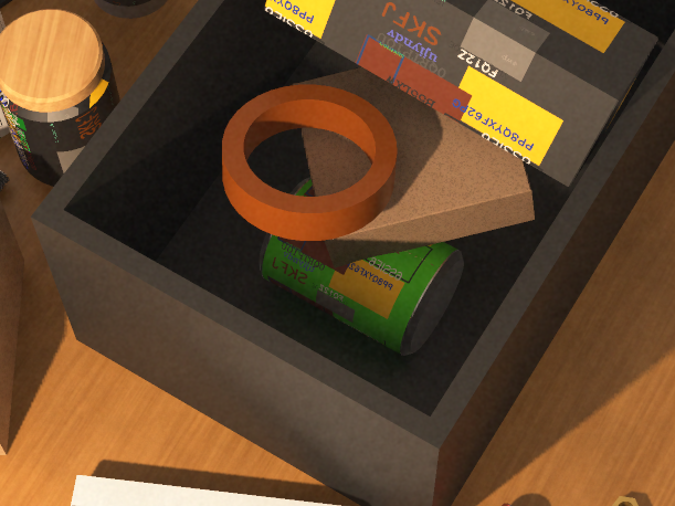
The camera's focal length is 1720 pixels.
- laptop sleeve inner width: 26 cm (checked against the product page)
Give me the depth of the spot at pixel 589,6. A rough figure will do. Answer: Around 100 cm.
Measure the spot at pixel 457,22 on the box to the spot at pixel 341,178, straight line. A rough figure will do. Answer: Around 12 cm.
